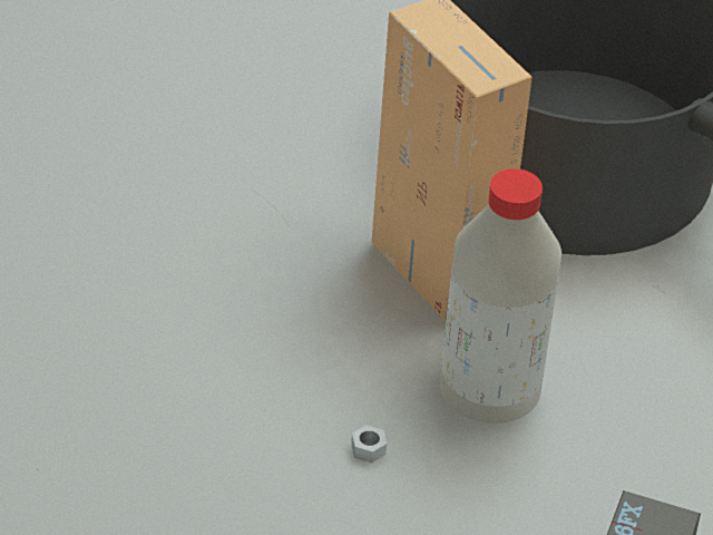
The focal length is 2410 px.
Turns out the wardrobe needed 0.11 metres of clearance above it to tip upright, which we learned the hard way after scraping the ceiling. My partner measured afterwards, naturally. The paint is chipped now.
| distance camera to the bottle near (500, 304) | 1.4 metres |
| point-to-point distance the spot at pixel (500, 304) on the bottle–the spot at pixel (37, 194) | 0.4 metres |
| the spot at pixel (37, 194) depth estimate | 1.6 metres |
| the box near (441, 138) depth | 1.5 metres |
